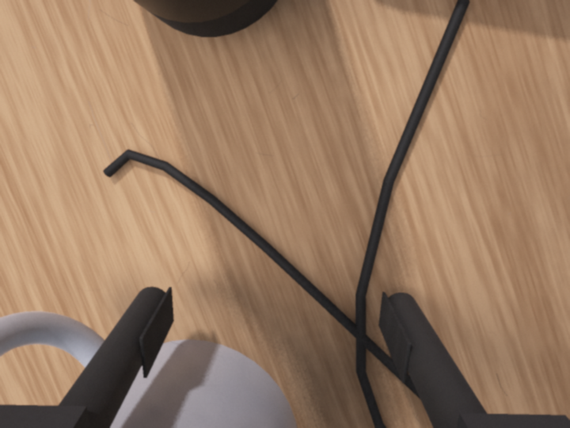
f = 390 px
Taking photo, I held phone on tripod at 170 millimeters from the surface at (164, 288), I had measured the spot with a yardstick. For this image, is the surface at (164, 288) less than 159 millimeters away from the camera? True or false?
false
